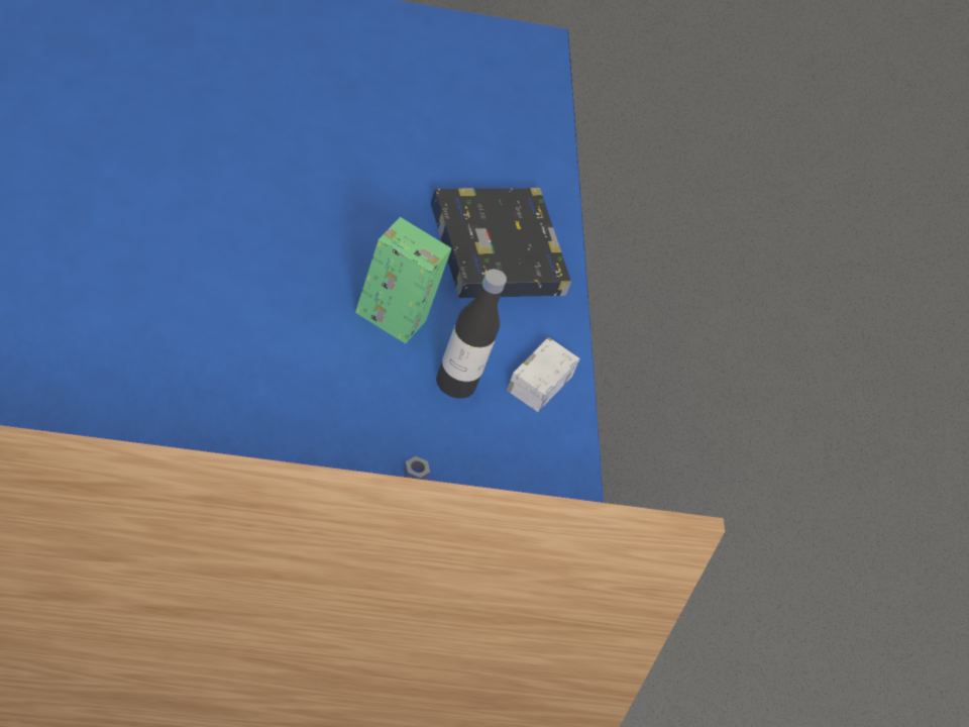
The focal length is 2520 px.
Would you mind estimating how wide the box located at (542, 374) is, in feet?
roughly 0.2 ft
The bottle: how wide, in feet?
Around 0.2 ft across.
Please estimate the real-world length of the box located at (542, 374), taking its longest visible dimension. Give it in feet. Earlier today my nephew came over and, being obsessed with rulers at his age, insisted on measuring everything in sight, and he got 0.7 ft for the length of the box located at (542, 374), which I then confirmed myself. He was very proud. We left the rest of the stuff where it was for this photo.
Using the given value, 0.7 ft.
